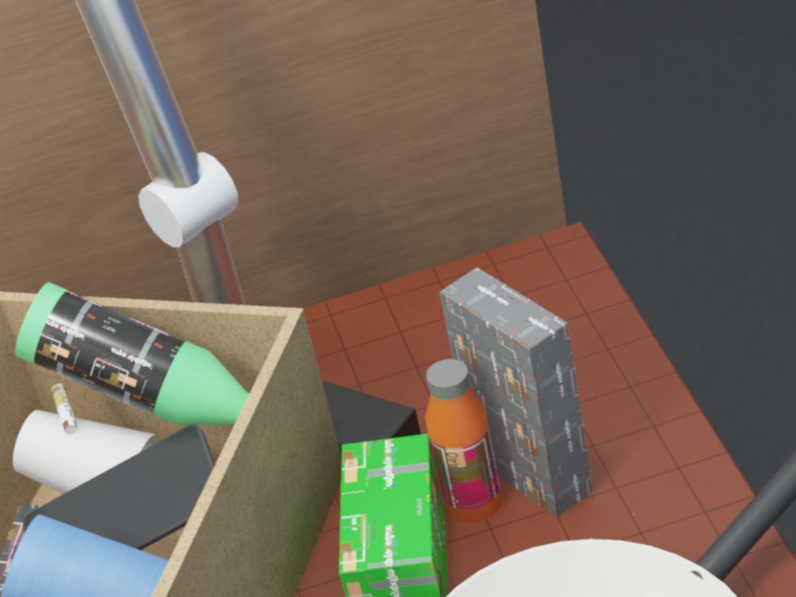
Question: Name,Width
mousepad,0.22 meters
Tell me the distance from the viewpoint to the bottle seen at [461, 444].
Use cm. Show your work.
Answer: True span ≈ 4.4 cm
Edges: (431, 447), (489, 434)
Apparent span = √((489 − 431)² + (447 − 434)²) = 59 px
Focal length ≈ 1840 px
Distance from the camera = focal length × true span ÷ apparent span = 1840 × 4.4 ÷ 59 = 137.2 cm
